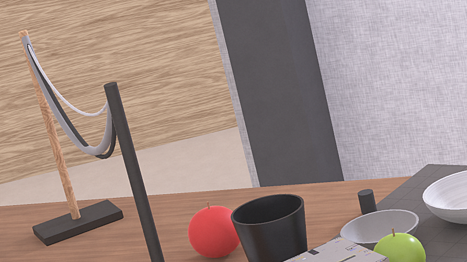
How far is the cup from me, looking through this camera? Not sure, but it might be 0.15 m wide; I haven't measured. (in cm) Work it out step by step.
Physical size ≈ 8.3 cm
Endpoints: (240, 242), (304, 216)
Size in pixels = √((304 − 240)² + (242 − 216)²) = 69 px
Focal length ≈ 1520 px
Distance = focal length × physical size ÷ size in pixels = 1520 × 8.3 ÷ 69 = 182.8 cm
